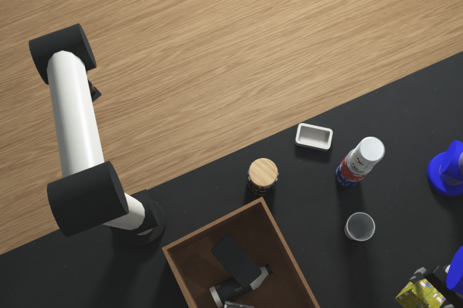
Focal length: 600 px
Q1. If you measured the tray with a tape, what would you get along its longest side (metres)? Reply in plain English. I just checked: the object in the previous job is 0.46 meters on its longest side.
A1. The longest visible dimension of the tray is 0.11 meters.

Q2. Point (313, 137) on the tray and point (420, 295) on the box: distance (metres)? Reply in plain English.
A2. In the real scene, point (313, 137) on the tray and point (420, 295) on the box are separated by 0.56 meters, point to point.

